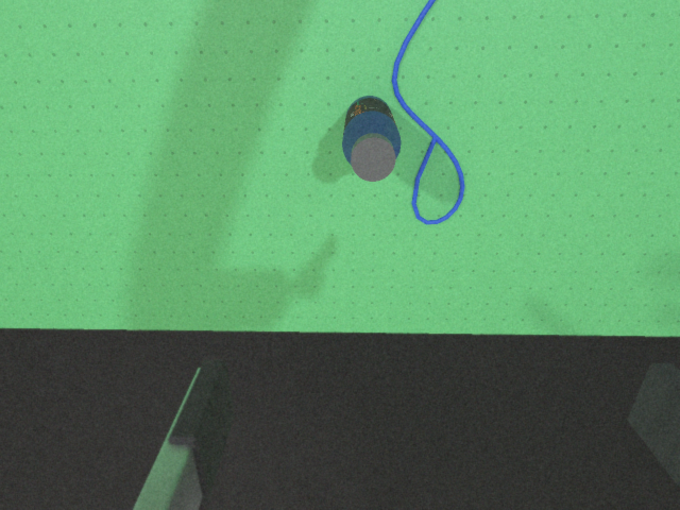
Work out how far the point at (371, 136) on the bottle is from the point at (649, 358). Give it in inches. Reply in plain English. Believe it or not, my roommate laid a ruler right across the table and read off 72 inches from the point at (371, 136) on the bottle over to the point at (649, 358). Going straight from the point at (371, 136) on the bottle to the point at (649, 358) covers 72 inches.
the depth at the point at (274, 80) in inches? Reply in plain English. Along the camera's viewing axis, the point at (274, 80) is 15 inches out.
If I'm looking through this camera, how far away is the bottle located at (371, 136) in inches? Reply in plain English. The camera is separated from the bottle located at (371, 136) by 10.8 inches.
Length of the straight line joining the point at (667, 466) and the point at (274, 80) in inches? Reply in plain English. The point at (667, 466) and the point at (274, 80) are 15 inches apart.
